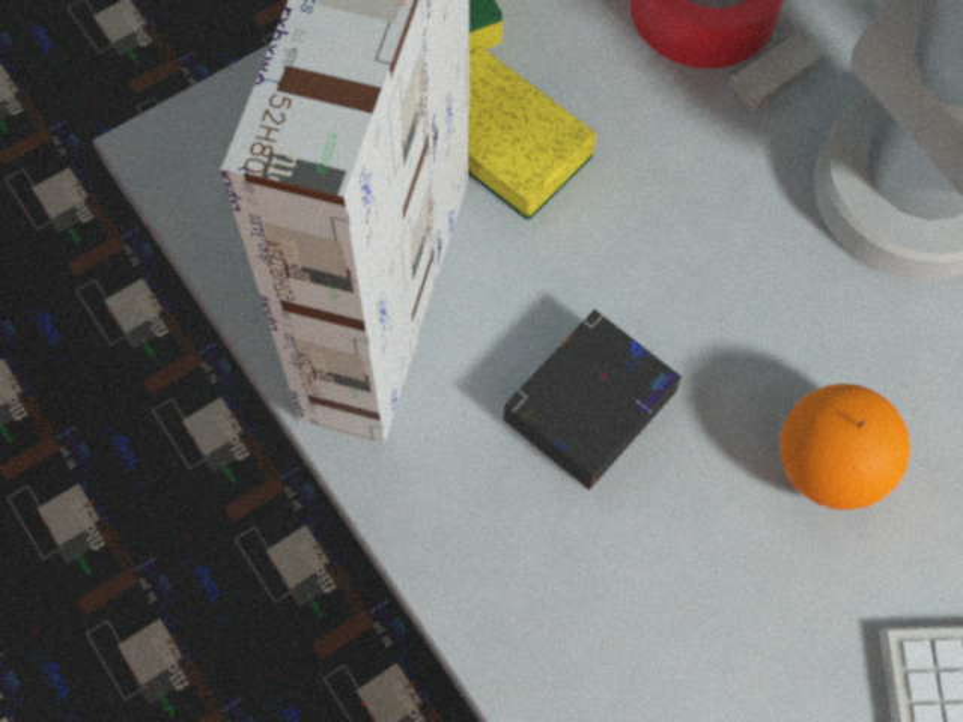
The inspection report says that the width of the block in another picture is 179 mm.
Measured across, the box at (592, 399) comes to 95 mm.
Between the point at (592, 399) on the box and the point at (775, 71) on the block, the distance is 296 mm.
